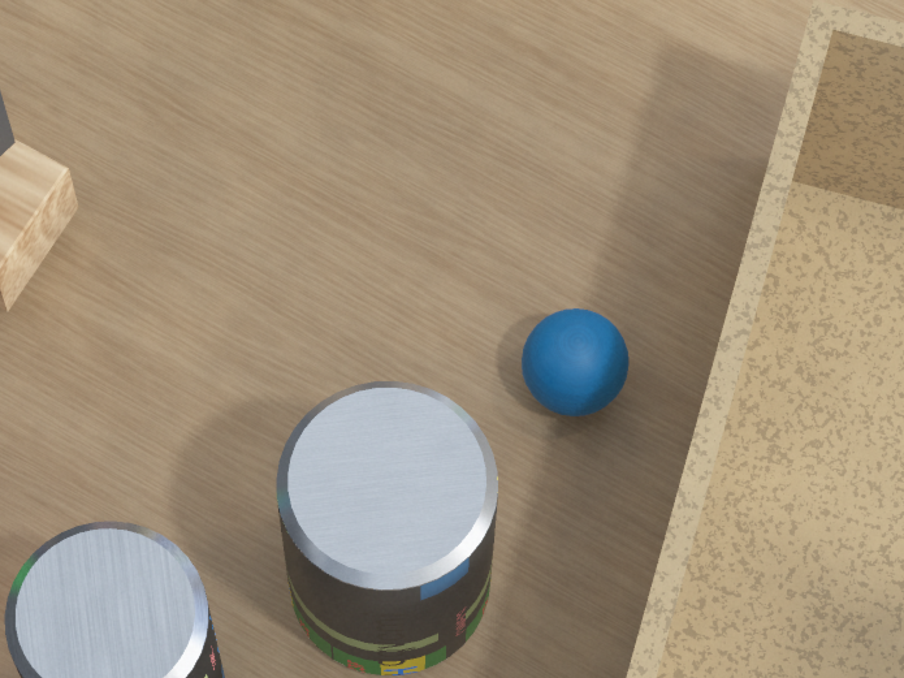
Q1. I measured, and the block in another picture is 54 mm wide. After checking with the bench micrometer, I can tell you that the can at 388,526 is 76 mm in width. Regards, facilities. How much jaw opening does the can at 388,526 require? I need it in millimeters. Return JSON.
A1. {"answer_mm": 76}

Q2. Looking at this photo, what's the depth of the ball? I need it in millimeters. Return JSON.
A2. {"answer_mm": 1098}

